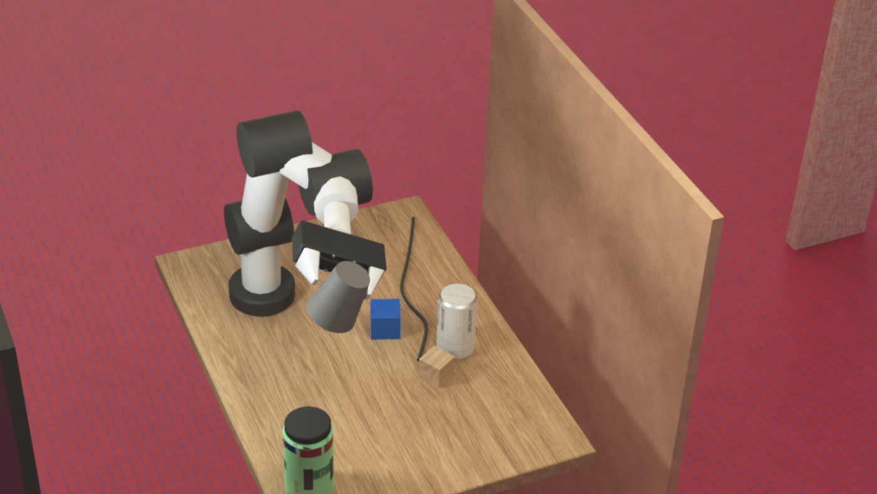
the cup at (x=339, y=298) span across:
0.07 m.
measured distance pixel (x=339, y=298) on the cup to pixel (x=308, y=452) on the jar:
0.25 m.
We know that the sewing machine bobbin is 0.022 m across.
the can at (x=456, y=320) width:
0.06 m.
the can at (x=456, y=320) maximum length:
0.13 m.
